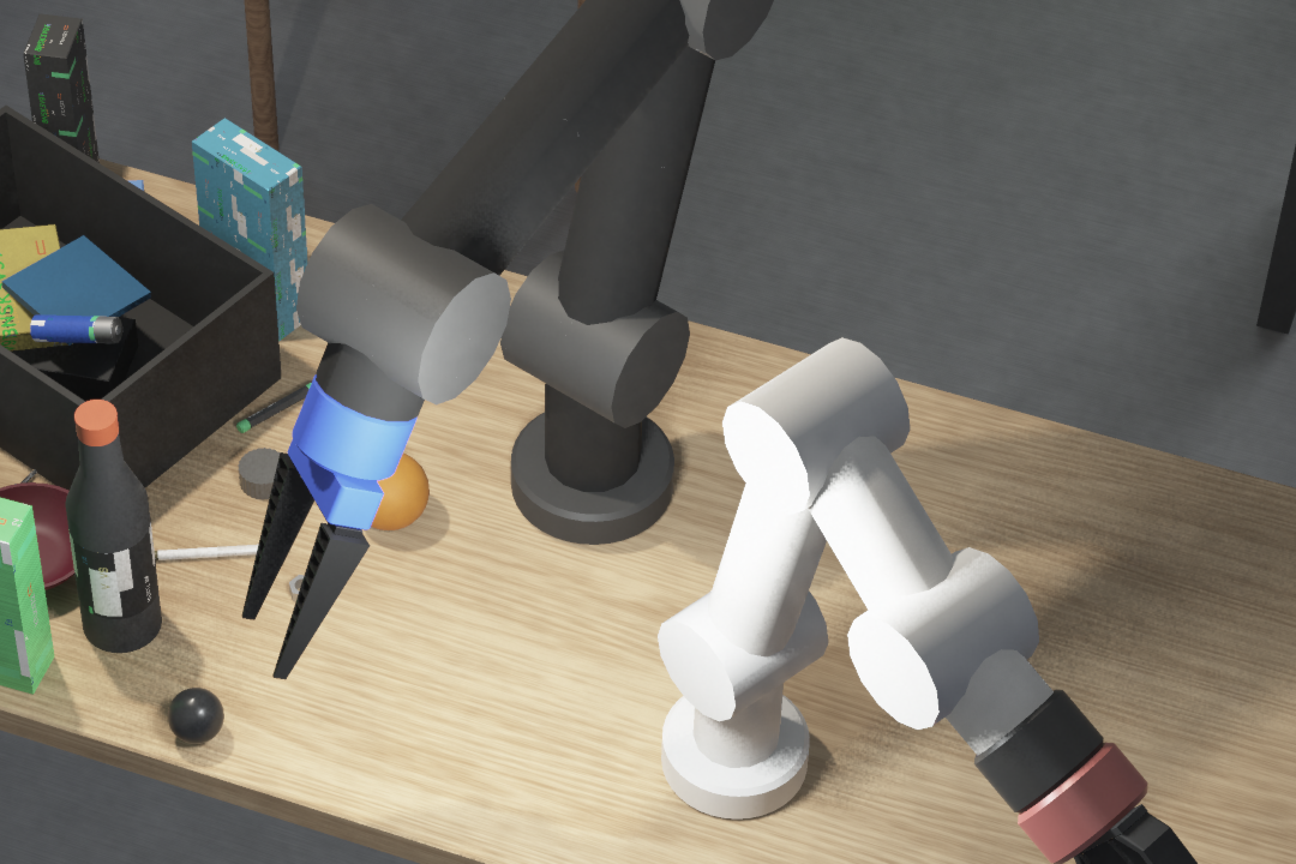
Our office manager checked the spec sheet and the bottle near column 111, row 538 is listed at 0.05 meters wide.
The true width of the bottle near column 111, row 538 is 0.05 meters.
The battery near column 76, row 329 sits 2.31 meters from the camera.
